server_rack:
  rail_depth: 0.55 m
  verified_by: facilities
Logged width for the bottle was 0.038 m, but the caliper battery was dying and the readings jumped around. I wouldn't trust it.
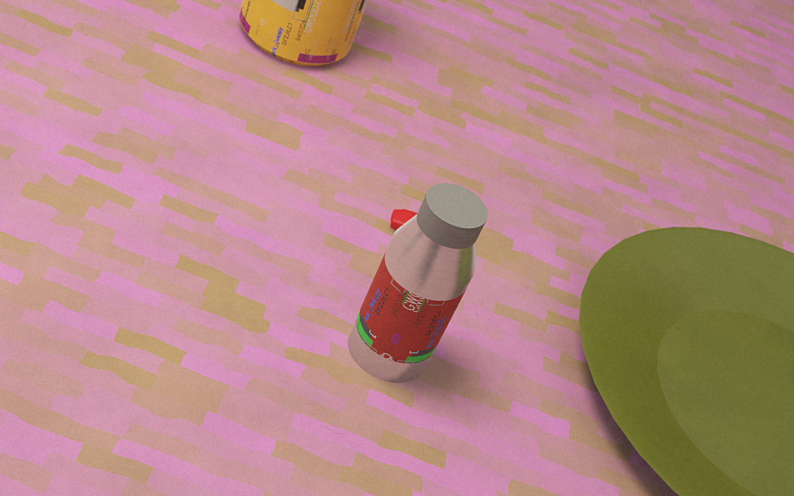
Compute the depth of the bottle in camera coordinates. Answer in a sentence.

Measured from the camera, the bottle is 0.554 m away.

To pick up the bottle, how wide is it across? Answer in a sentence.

For the bottle, the width is 0.041 m.

